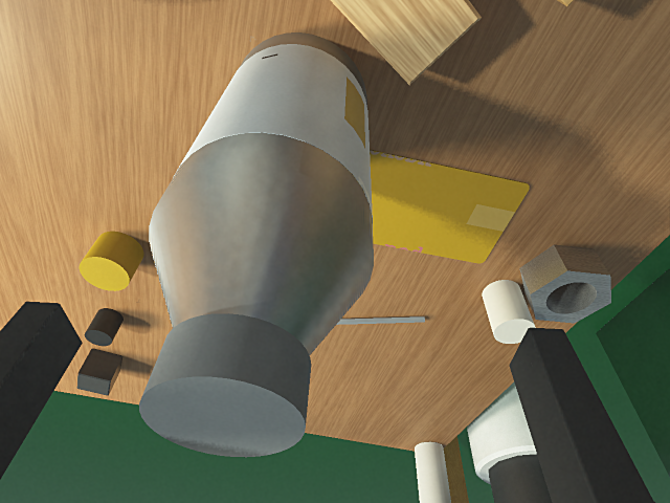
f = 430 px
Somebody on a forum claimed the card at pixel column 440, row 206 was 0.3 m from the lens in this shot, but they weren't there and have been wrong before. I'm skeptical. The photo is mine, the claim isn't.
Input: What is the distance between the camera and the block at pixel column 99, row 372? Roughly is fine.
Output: Its depth is about 0.3 m.
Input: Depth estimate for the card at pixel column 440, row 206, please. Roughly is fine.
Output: I'd say 0.21 m.
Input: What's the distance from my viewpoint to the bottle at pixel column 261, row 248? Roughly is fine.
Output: It's 0.09 m away.
